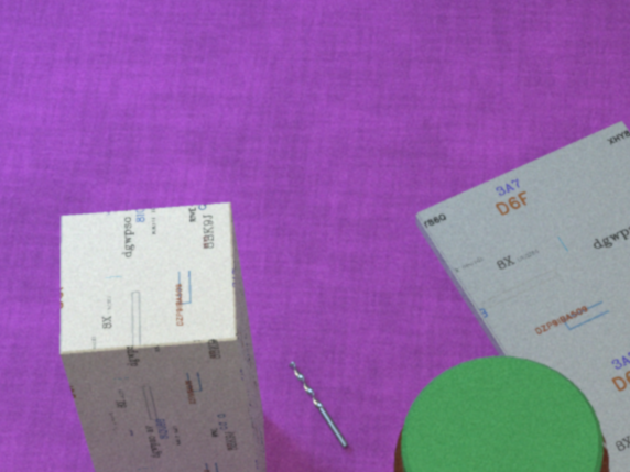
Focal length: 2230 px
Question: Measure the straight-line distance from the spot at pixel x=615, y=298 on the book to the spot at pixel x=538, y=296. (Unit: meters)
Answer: 0.038 m

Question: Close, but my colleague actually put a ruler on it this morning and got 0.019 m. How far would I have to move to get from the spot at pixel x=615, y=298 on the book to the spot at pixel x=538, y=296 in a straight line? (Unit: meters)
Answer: 0.019 m

